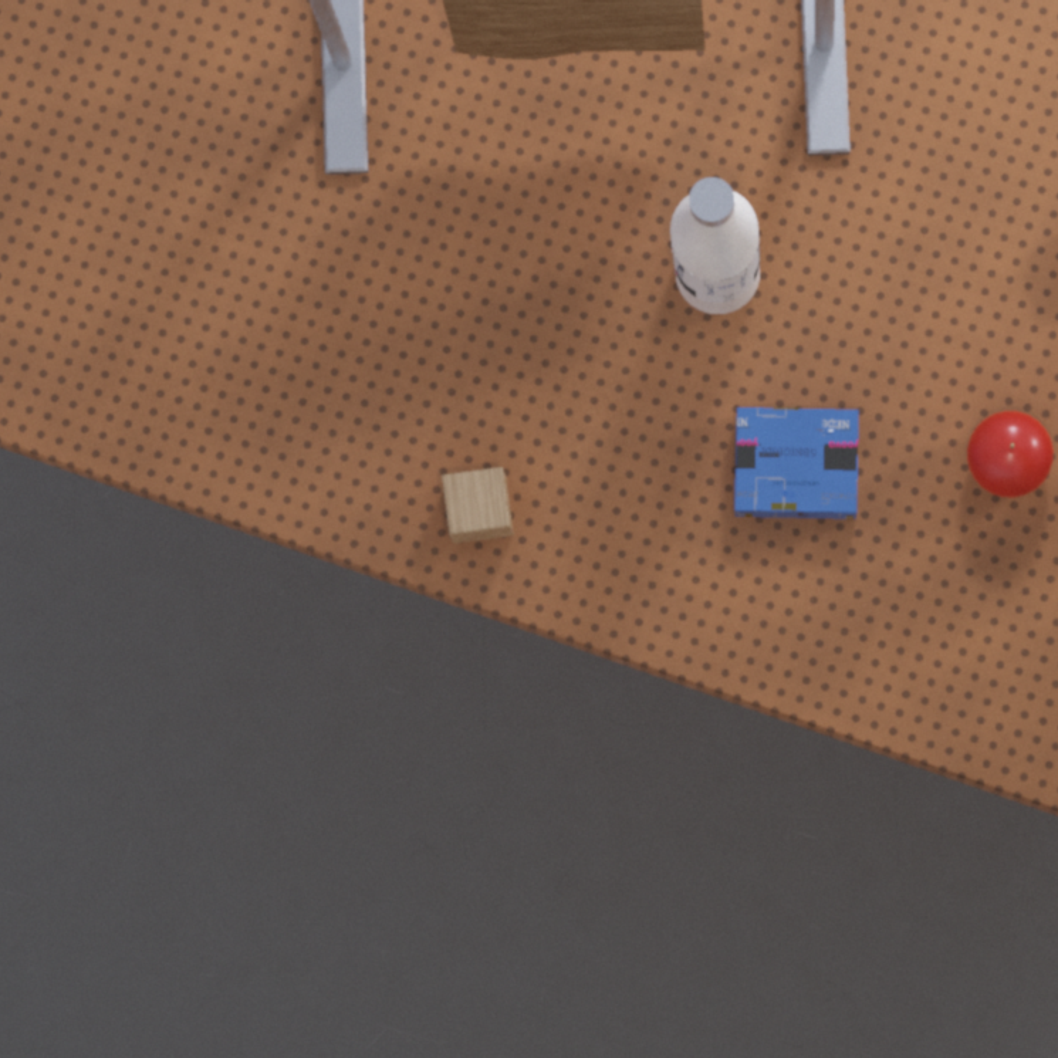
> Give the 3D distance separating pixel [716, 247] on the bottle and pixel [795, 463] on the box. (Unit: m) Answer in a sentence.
The straight-line distance between pixel [716, 247] on the bottle and pixel [795, 463] on the box is 0.2 metres.
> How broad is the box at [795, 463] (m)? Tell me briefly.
Edge to edge, the box at [795, 463] spans 0.08 metres.
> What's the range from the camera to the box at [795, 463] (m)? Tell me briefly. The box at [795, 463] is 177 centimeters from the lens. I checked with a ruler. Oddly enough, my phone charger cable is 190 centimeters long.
The box at [795, 463] sits 1.77 metres from the camera.
